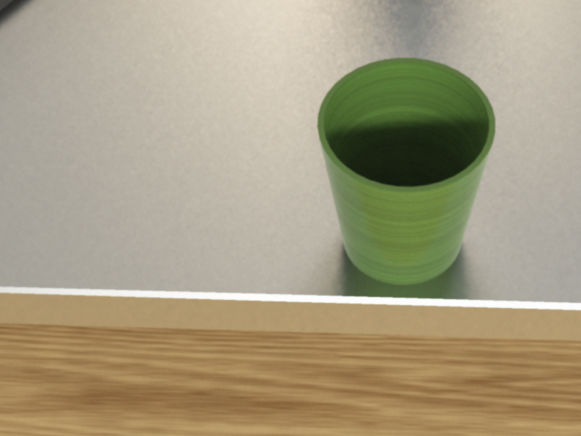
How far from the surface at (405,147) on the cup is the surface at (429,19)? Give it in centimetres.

approx. 12.6 cm

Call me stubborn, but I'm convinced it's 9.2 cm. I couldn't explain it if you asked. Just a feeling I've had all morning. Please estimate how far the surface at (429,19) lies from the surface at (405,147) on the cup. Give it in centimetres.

approx. 12.6 cm

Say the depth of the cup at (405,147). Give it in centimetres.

approx. 119.3 cm

